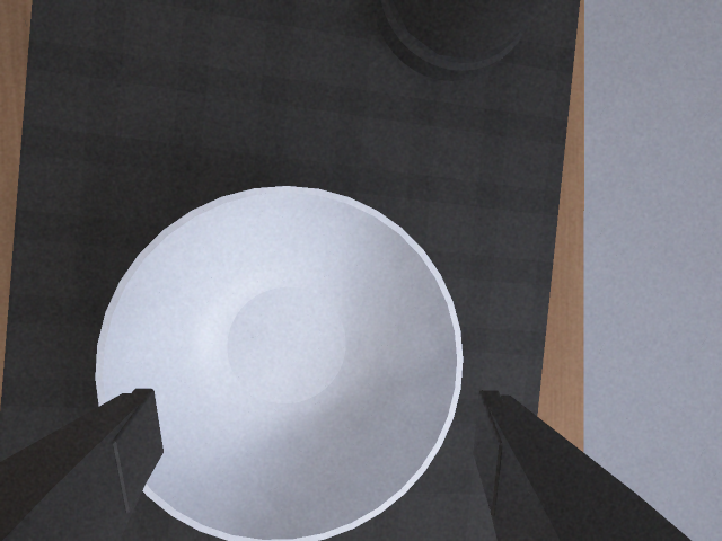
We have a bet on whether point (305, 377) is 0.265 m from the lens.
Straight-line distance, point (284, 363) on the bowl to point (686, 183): 1.189 m.
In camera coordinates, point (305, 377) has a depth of 0.283 m.
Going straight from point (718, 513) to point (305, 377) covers 1.363 m.
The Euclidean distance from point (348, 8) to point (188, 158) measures 0.124 m.
